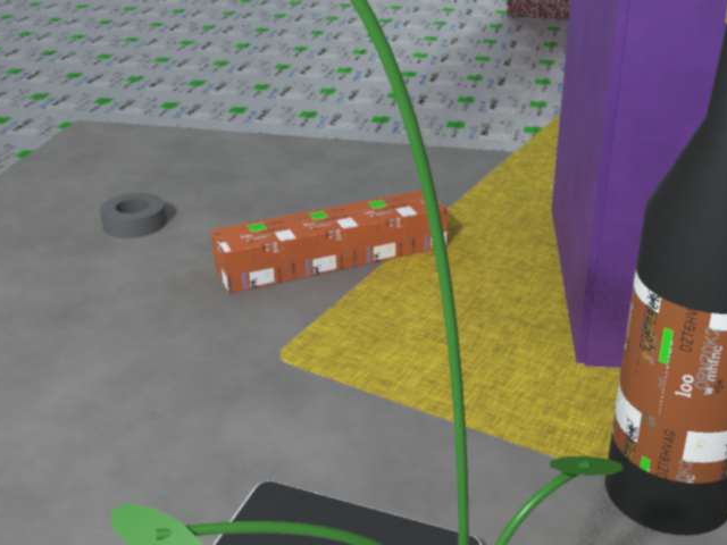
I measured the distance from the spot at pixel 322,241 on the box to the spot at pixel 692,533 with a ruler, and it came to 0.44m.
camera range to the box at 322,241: 0.899m
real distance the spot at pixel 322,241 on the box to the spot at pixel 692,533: 0.44m
